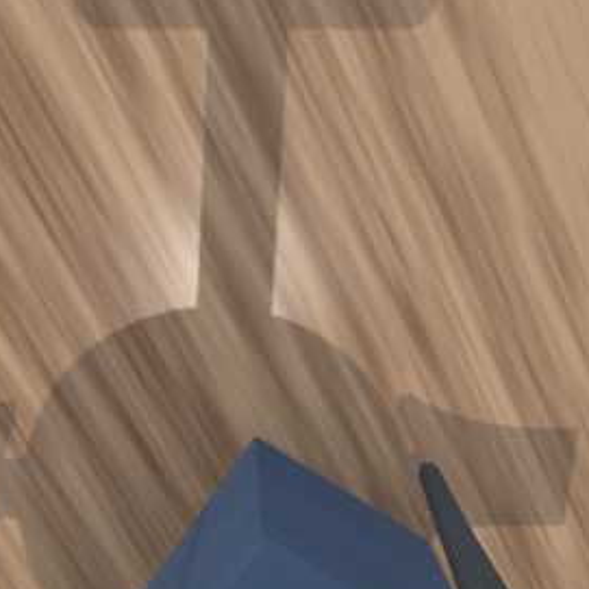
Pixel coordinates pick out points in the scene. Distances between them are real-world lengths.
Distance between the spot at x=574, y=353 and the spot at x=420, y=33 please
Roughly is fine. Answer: ~10 centimeters
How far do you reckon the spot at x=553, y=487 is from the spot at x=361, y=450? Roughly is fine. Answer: ~6 centimeters
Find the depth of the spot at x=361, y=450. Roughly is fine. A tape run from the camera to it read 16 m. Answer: 16 m can't be right. It looks like about 16 centimeters.
